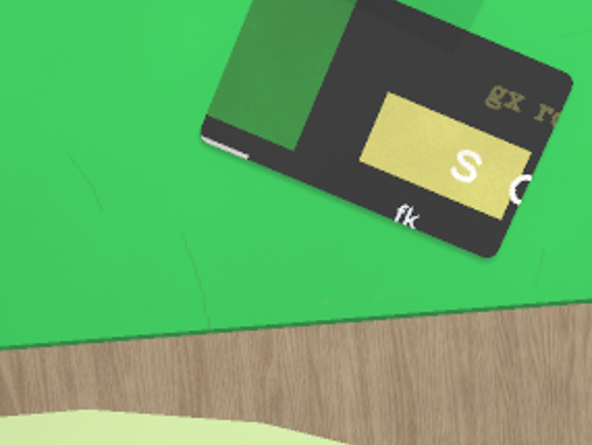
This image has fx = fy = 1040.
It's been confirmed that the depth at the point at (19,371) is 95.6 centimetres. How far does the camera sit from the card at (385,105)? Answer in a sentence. It's 20 centimetres away.
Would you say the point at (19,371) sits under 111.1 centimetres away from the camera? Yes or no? yes
